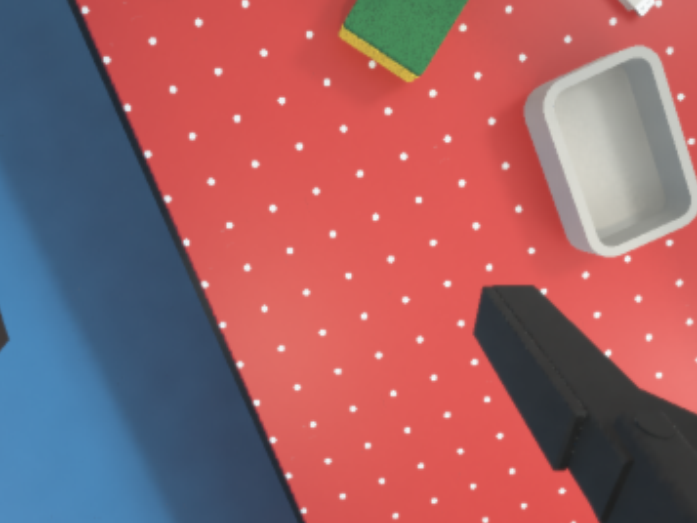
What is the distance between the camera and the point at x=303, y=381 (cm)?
41.7
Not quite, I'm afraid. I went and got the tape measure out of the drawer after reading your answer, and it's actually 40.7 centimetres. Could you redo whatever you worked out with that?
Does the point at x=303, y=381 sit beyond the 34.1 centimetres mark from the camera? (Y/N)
Y
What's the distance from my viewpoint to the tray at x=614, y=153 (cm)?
41.1
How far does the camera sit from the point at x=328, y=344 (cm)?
40.5
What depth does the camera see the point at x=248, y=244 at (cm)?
37.8
